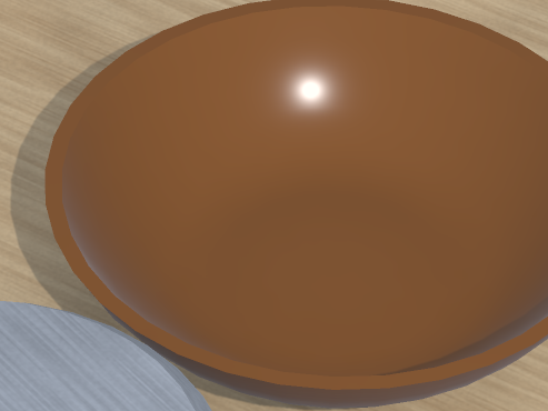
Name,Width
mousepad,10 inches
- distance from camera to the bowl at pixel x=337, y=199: 23 inches.
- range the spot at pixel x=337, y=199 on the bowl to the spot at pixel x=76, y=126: 2 inches.
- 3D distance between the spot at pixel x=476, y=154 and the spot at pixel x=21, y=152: 3 inches.
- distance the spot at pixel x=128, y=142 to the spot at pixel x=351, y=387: 3 inches.
